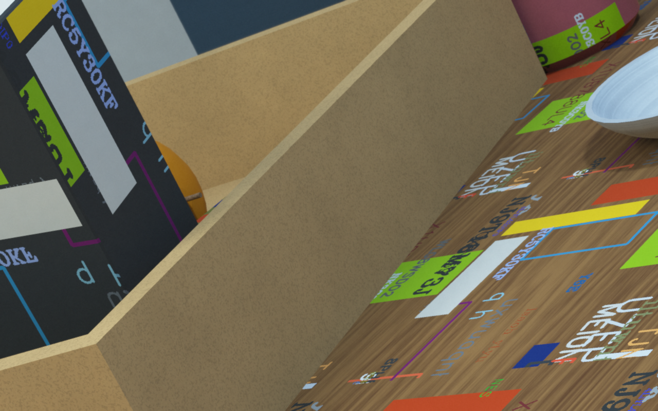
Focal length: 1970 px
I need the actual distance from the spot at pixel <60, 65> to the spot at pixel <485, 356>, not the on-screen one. 18.9 cm
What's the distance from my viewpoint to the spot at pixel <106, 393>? 68.3 cm
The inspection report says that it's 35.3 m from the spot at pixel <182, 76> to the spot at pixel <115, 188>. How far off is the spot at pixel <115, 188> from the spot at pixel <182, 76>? About 35.3 cm, going by the photo. Is 35.3 m a typo?
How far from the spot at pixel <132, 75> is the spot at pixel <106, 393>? 90.8 cm
